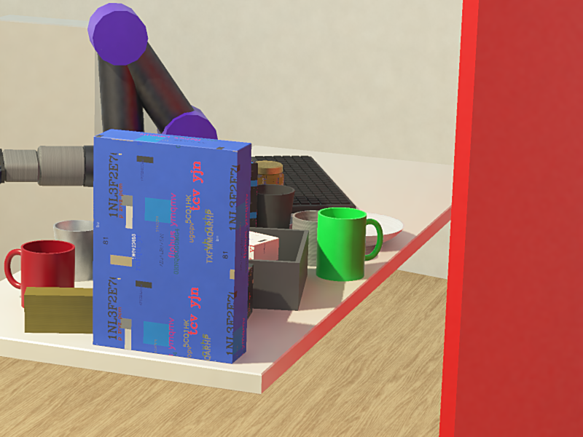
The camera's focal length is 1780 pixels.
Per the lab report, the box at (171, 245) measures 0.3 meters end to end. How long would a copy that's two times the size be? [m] 0.6 meters
